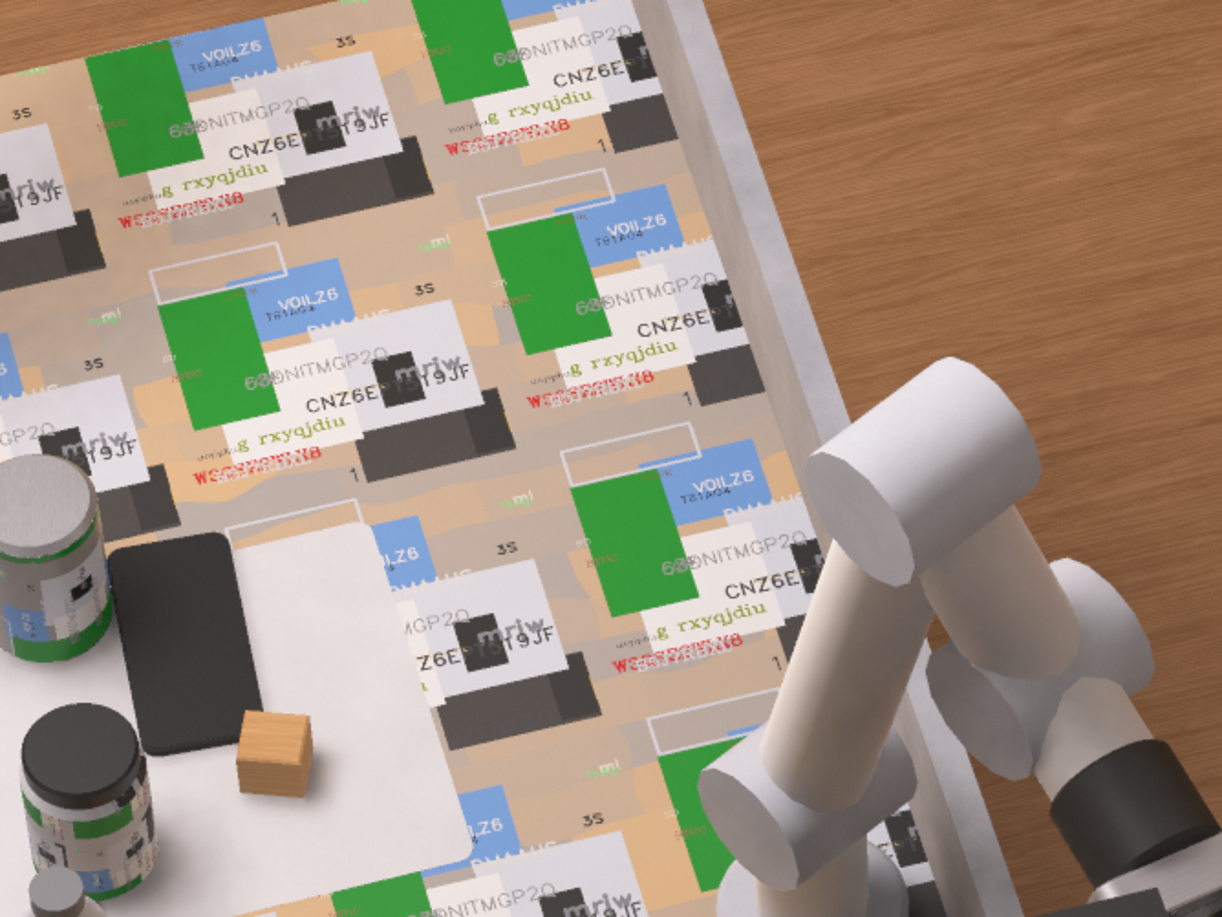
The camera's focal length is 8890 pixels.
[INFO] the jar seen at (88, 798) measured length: 0.12 meters.
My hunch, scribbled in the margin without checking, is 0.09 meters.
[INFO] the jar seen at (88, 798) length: 0.12 meters.
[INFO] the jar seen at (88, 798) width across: 0.07 meters.
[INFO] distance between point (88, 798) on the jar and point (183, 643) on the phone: 0.2 meters.
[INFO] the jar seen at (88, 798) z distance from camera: 4.96 meters.
